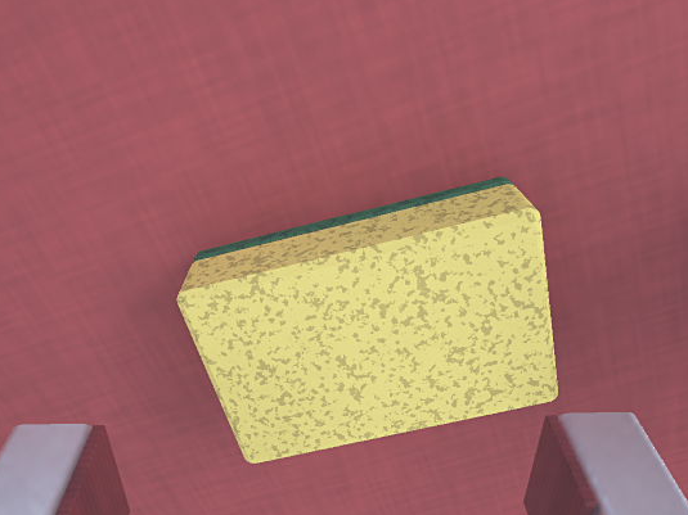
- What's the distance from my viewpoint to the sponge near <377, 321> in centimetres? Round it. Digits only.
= 16
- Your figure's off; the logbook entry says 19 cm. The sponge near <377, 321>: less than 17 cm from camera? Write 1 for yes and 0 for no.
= 0
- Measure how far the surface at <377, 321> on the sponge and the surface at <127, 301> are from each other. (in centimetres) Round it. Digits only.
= 10
